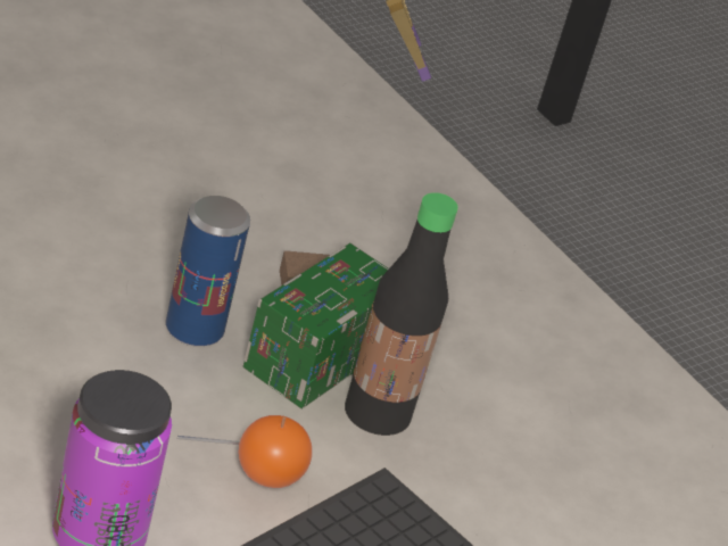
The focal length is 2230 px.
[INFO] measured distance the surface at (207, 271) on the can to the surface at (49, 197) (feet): 0.8
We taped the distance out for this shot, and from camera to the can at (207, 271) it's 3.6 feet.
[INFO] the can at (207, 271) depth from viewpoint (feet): 3.6
